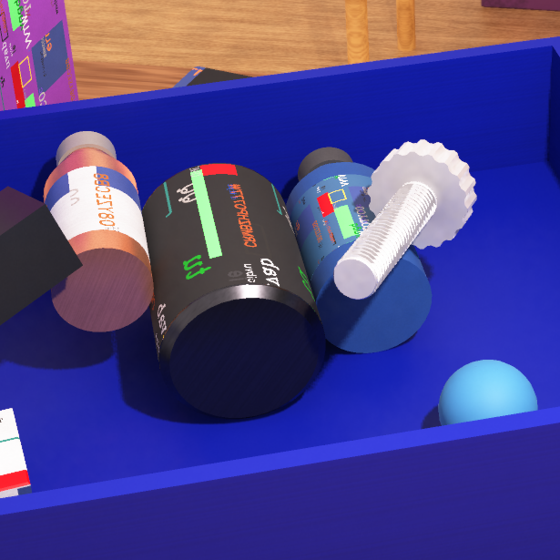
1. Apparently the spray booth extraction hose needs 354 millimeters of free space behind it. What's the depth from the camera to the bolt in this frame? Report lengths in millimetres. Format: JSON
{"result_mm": 751}
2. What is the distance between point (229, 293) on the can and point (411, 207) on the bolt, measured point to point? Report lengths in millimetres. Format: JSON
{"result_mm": 90}
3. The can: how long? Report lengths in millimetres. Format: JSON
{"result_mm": 125}
